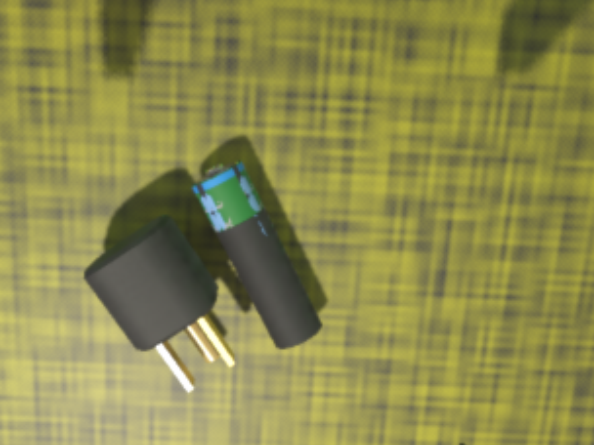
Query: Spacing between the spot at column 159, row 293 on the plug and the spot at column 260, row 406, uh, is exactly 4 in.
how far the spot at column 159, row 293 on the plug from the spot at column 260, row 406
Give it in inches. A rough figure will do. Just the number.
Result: 4
